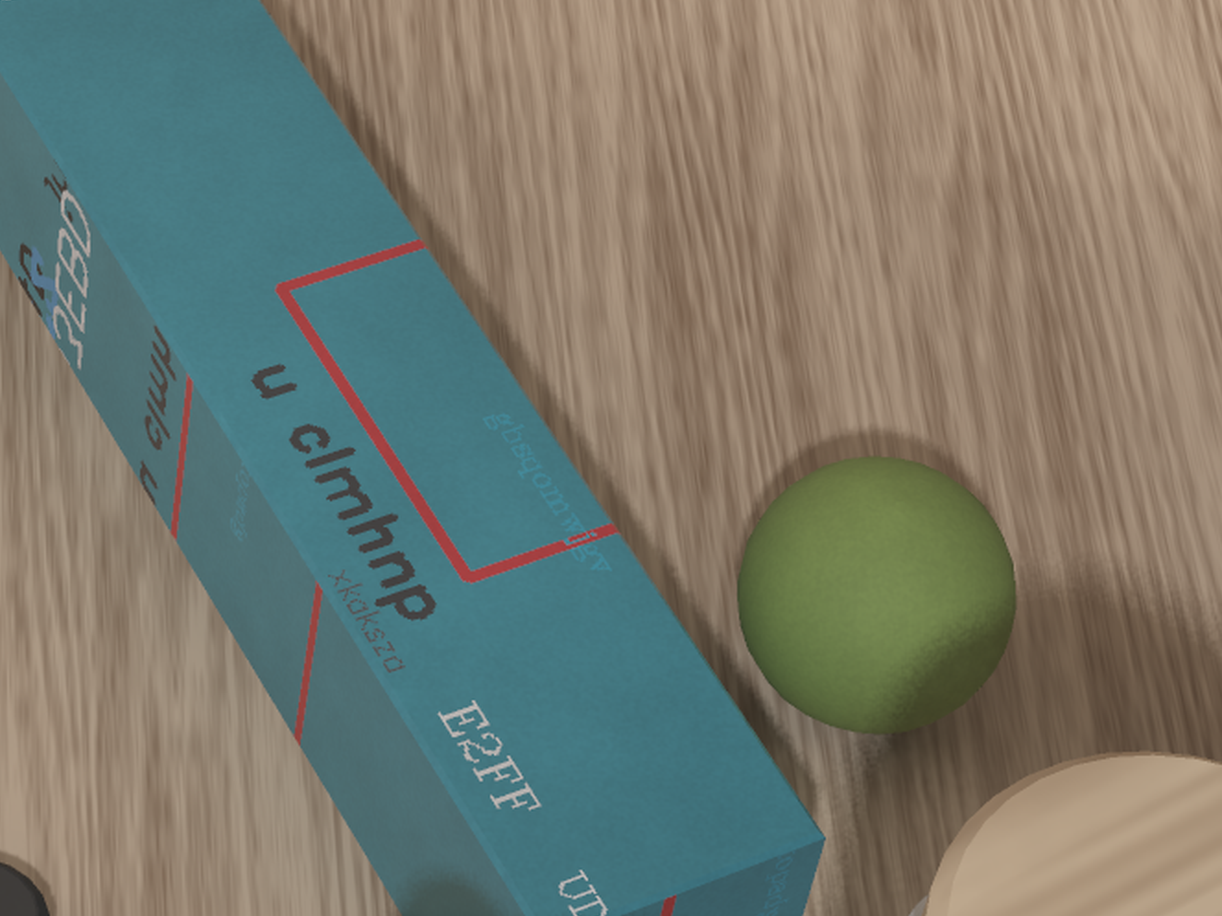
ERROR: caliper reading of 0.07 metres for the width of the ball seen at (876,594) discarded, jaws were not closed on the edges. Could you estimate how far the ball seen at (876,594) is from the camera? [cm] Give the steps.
Physical span ≈ 3.9 cm
Endpoints: (758, 666), (995, 524)
Span in pixels = √((995 - 758)² + (666 - 524)²) = 276 px
Focal length ≈ 4770 px
Distance = focal length × physical span / span in pixels = 4770 × 3.9 / 276 = 67.4 cm
